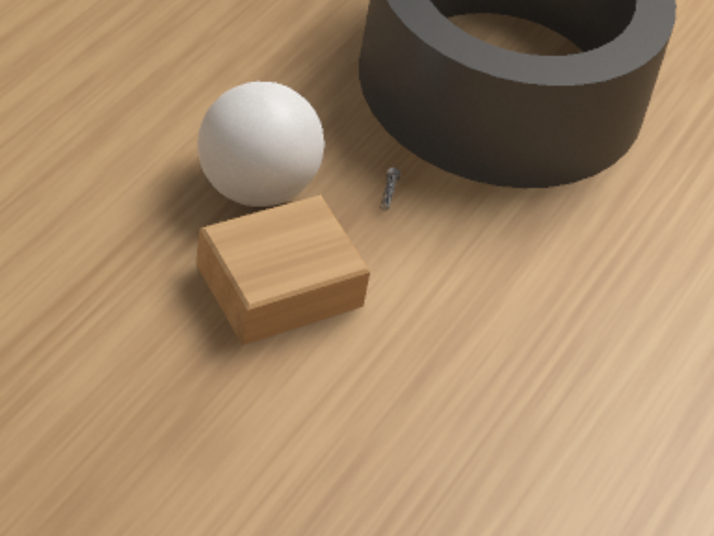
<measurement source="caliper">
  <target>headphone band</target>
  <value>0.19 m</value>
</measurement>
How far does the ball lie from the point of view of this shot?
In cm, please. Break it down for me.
Actual span ≈ 3.8 cm
Endpoints: (198, 144), (322, 144)
Span in the image = 322 − 198 = 124 px
Focal length ≈ 1880 px
Distance from the camera = focal length × actual span / span in the image = 1880 × 3.8 / 124 = 57.6 cm
